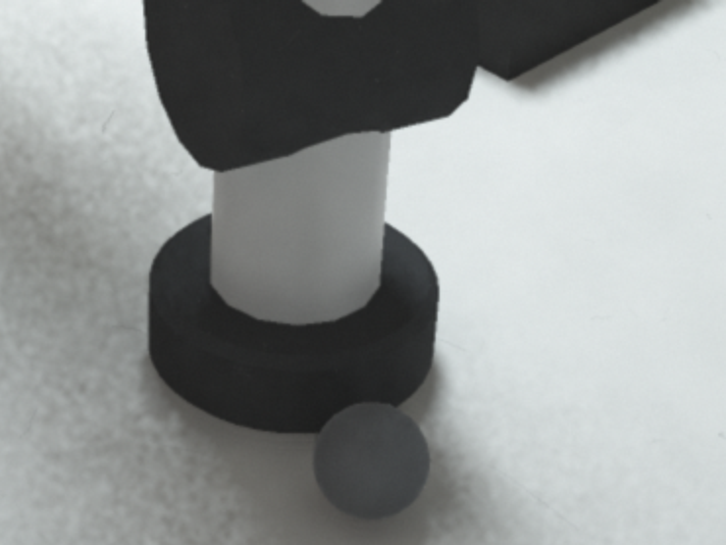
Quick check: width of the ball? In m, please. That'd be about 0.039 metres.
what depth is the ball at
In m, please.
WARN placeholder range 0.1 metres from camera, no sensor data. It's roughly 0.948 metres from the lens.
